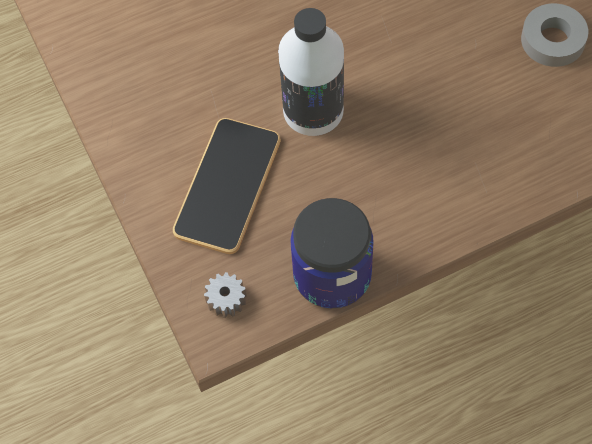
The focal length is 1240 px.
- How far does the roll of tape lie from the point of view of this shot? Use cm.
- 132.7 cm
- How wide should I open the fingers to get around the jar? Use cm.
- 7.4 cm
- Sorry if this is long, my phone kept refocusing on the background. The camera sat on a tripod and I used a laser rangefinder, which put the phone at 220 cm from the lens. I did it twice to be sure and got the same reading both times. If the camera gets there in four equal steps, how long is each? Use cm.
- 55 cm
